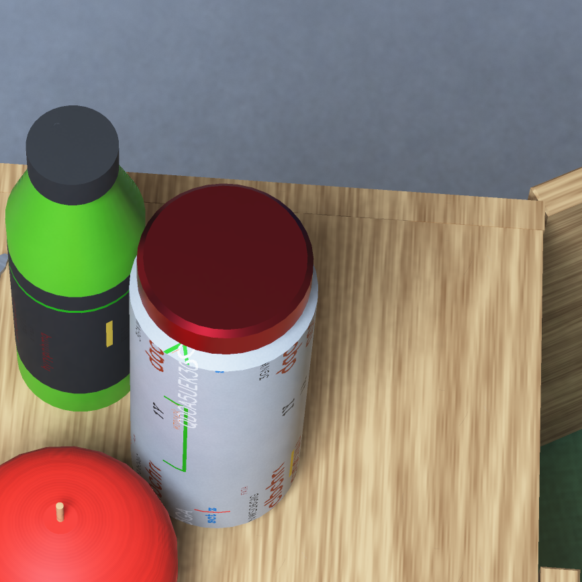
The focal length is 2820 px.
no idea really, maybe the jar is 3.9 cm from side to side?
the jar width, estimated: 5.9 cm
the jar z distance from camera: 88.5 cm
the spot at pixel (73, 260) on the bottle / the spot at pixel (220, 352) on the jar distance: 7.3 cm
